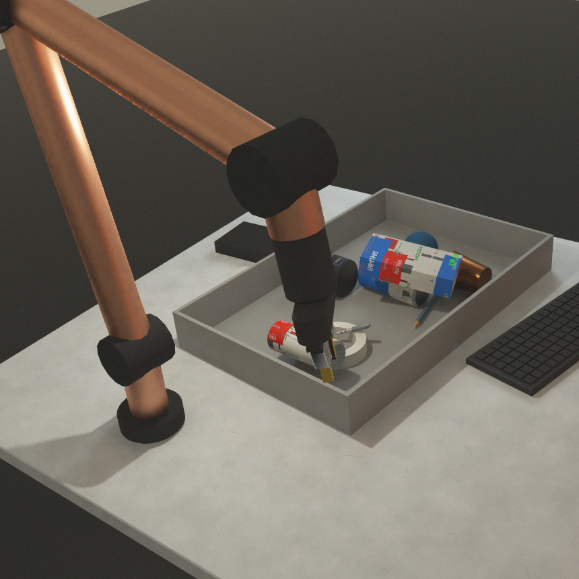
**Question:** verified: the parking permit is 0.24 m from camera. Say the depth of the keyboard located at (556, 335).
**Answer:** 1.449 m

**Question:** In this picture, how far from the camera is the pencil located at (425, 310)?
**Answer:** 1.56 m

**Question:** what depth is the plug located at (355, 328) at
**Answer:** 1.491 m

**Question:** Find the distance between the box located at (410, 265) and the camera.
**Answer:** 1.521 m

